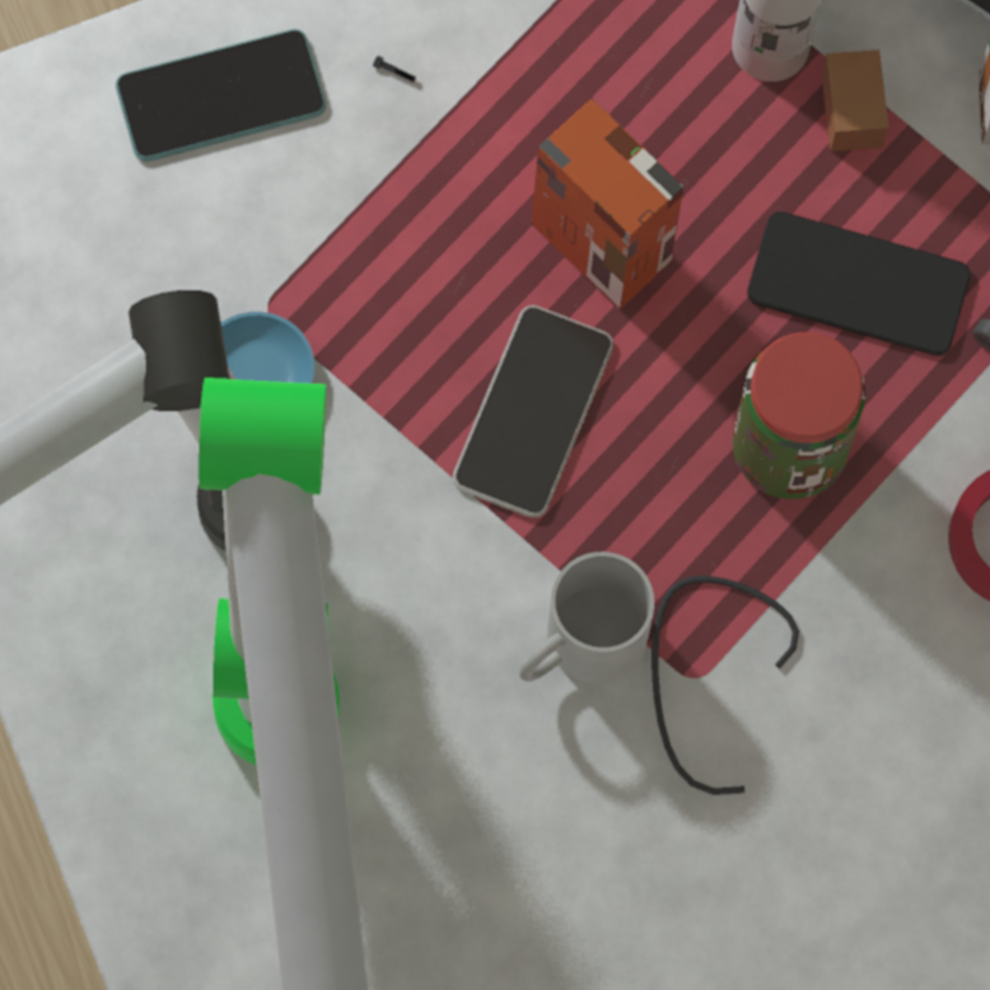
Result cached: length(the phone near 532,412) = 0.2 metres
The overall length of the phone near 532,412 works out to 0.2 metres.
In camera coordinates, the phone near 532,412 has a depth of 4.37 metres.
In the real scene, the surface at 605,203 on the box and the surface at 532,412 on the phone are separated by 0.26 metres, point to point.
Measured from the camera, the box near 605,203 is 4.22 metres away.
